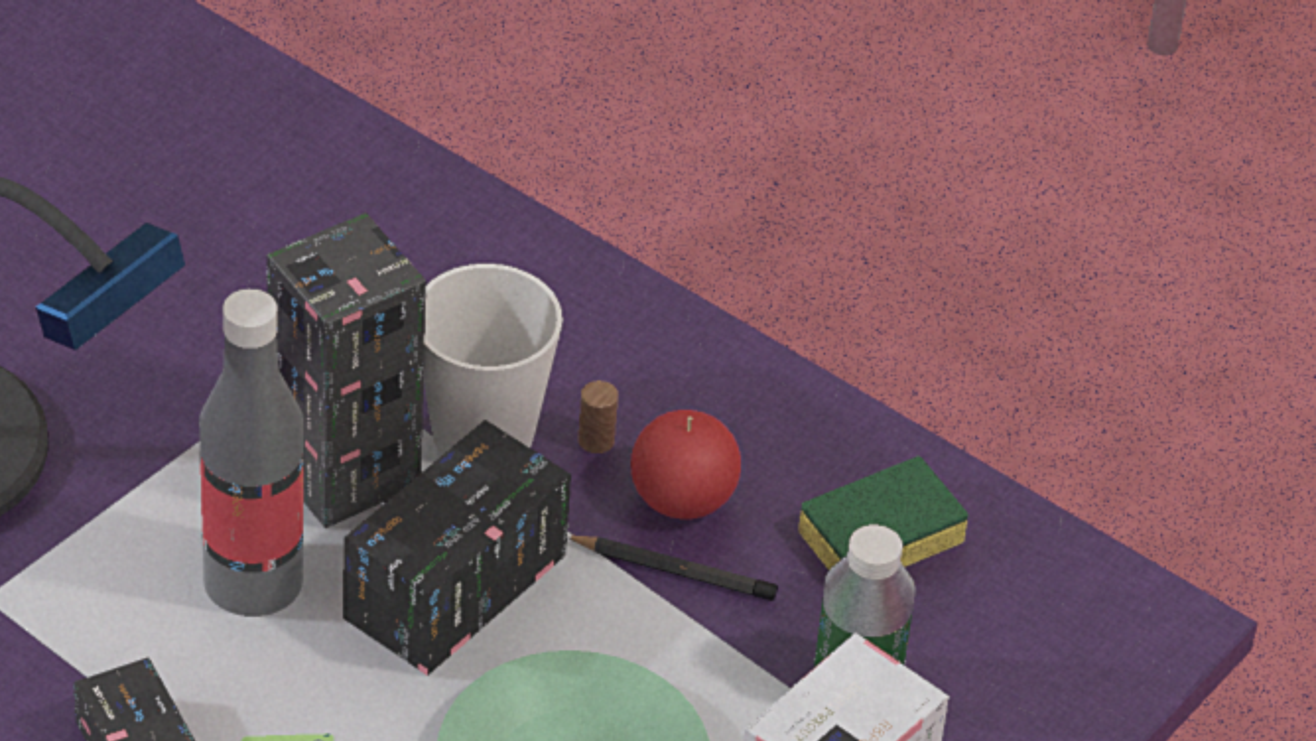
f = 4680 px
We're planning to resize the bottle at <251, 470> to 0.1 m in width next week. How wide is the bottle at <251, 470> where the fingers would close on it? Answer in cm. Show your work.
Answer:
Depth ≈ 269.8 cm
Endpoints: (201, 453), (302, 453)
Size in the image = 302 − 201 = 101 px
True size = depth × size in the image ÷ focal length = 269.8 × 101 ÷ 4680 = 5.8 cm
